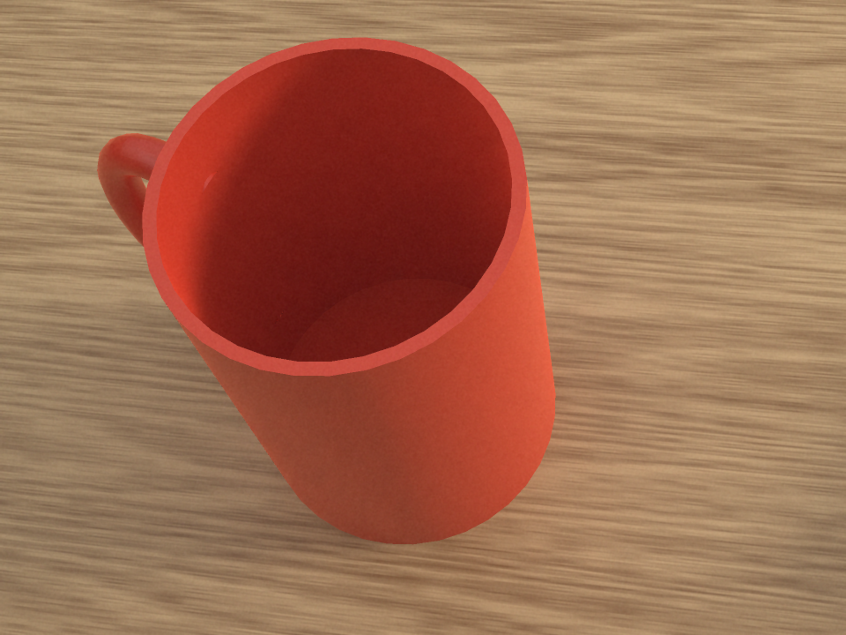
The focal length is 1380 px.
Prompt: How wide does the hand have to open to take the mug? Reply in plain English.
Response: Maybe 74 mm.

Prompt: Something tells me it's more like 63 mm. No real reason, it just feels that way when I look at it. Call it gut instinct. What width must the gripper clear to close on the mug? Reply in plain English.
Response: I'd estimate 74 mm.

